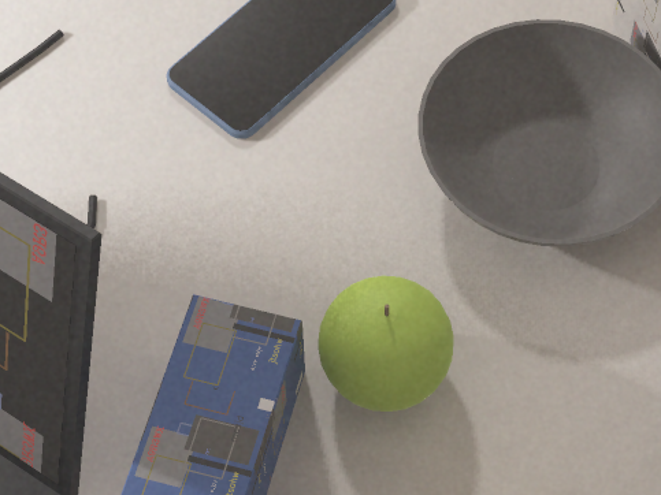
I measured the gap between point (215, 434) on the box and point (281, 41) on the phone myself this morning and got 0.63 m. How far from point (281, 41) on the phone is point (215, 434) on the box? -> 0.63 m.
